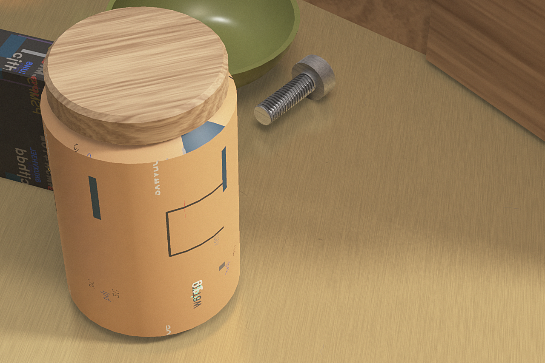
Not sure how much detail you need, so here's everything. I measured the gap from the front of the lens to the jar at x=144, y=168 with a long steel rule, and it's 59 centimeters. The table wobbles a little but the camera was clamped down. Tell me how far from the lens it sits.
59 centimeters from the camera.
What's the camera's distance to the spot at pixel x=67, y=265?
That's 67.1 centimeters.
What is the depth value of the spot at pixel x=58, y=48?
The depth is 61 centimeters.
